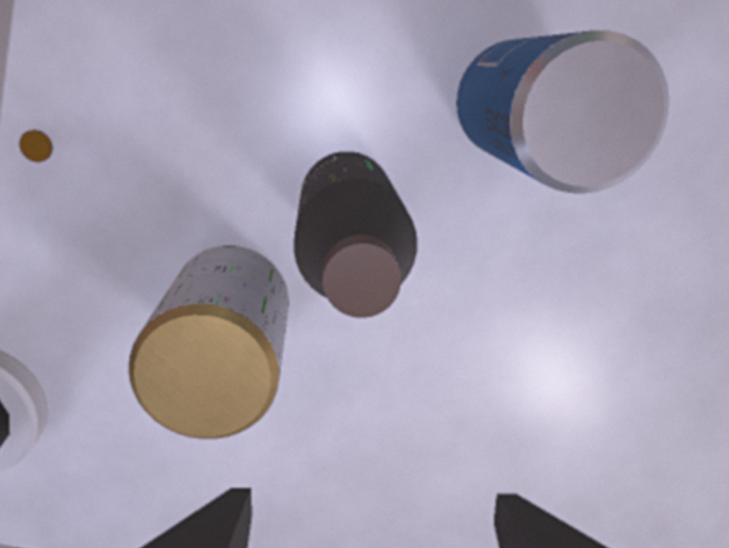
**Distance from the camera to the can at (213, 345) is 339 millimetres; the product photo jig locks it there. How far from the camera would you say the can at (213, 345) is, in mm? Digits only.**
339

